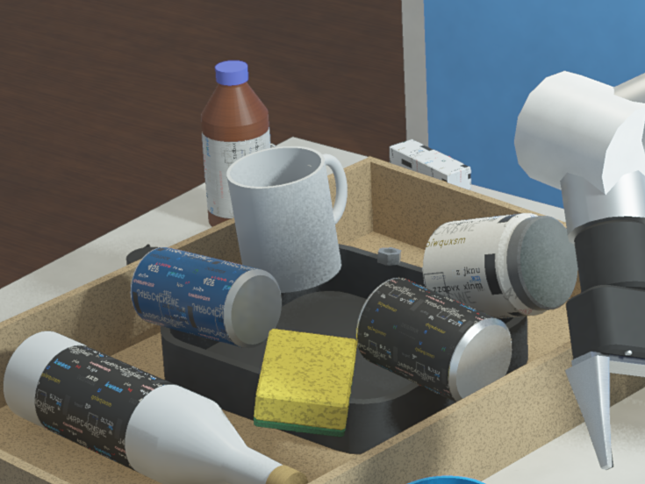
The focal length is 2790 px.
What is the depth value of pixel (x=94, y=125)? about 4.62 m
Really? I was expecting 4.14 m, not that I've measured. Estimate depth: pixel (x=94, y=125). about 4.62 m
